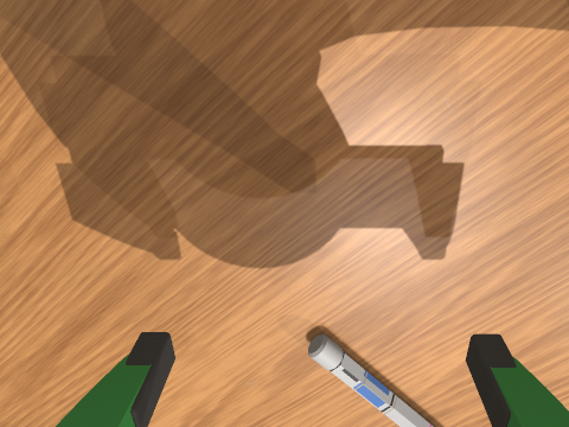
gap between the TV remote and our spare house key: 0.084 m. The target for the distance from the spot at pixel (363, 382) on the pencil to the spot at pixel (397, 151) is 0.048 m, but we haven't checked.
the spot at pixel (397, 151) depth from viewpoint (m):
0.114
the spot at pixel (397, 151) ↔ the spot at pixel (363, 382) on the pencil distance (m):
0.083
